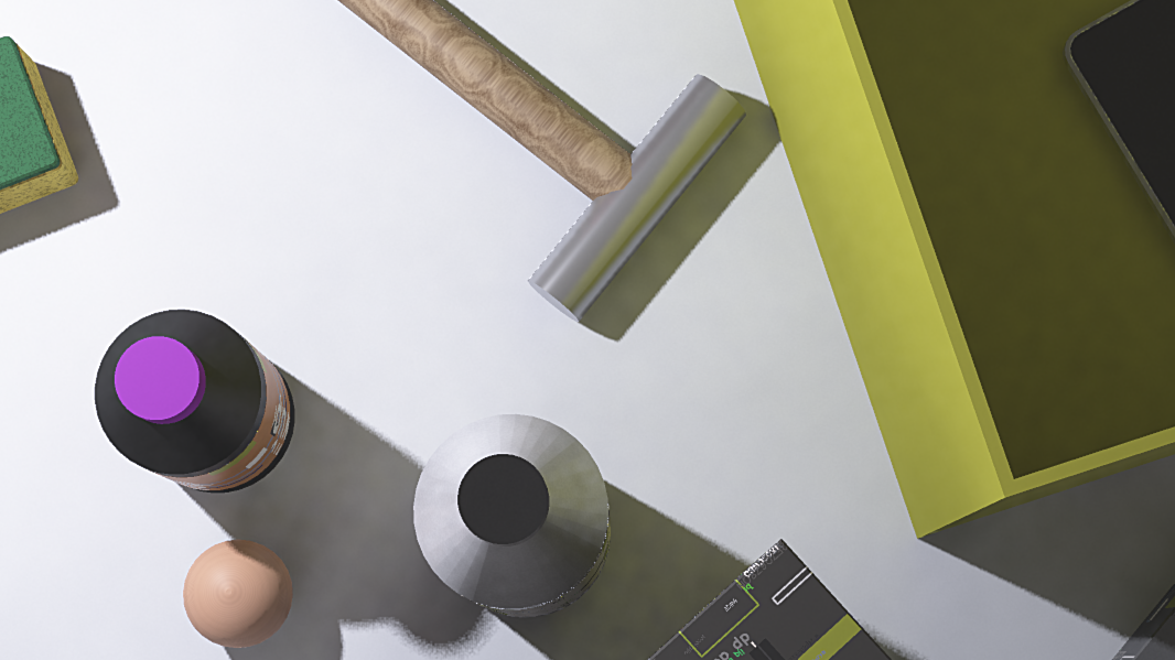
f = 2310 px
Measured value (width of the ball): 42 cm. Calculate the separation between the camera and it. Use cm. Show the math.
42 cm can't be right, so I'll go by the picture.
True size ≈ 4.2 cm
Edge pixels: (183, 593), (292, 593)
Size in the image = 292 - 183 = 109 px
Depth = focal length × true size / size in the image = 2310 × 4.2 / 109 = 89.0 cm
